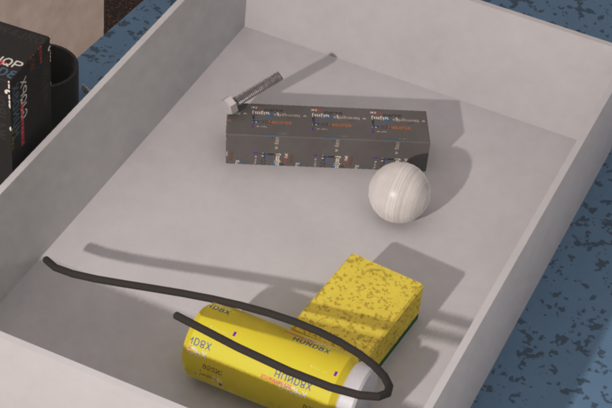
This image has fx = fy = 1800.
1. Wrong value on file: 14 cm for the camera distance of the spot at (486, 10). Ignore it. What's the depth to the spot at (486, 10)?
171 cm
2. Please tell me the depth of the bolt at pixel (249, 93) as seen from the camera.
168 cm
